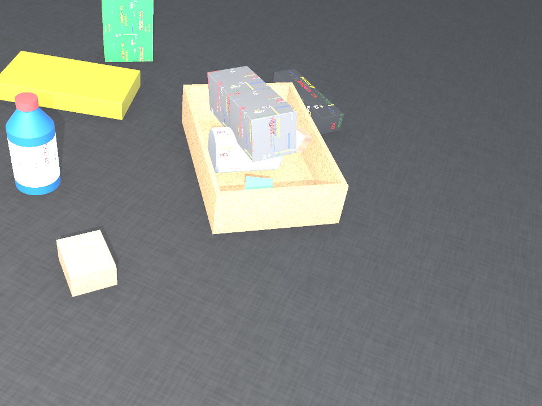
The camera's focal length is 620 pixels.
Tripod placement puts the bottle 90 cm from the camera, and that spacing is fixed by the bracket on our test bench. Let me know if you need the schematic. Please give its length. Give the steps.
Depth ≈ 90.0 cm (as stated)
Edges: (24, 92), (41, 194)
Size in the image = sqrt((41 - 24)^2 + (194 - 92)^2) = 103 px
Real size = depth * size in the image / focal length = 90.0 * 103 / 620 = 15.0 cm
